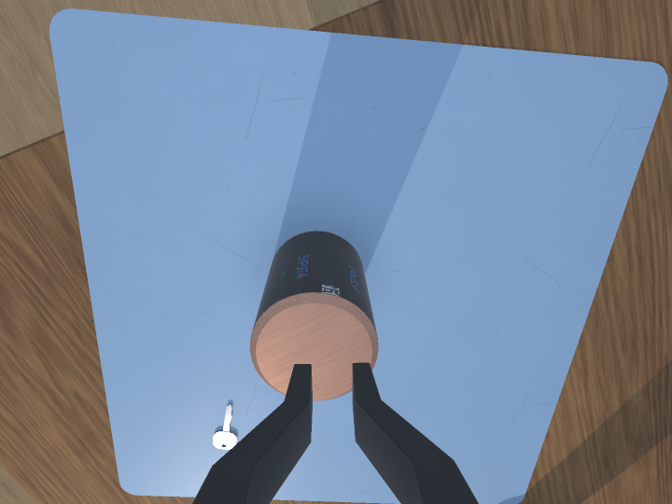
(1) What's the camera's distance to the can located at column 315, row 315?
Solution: 23 cm
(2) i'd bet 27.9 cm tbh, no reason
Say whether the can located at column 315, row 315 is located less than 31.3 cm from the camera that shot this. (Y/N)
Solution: Y
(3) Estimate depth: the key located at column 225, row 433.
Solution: 39.8 cm
